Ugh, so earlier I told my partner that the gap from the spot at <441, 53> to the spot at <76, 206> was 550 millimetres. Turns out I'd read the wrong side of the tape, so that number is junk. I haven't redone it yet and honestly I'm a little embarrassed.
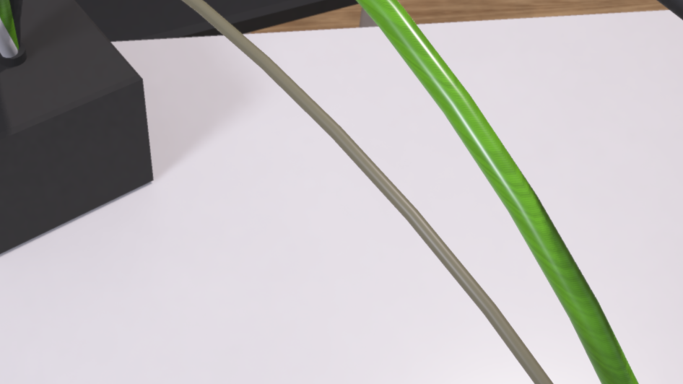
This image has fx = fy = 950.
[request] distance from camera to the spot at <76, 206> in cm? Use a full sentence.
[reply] The scene depth at the spot at <76, 206> is 48.5 cm.
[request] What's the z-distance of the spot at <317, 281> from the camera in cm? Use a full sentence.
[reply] The distance from the camera to the spot at <317, 281> is 48 cm.
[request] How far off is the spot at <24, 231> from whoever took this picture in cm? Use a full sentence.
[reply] The depth of the spot at <24, 231> is 47.2 cm.
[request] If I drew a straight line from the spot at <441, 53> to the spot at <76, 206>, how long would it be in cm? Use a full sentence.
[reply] A straight line from the spot at <441, 53> to the spot at <76, 206> would be 24.7 cm long.
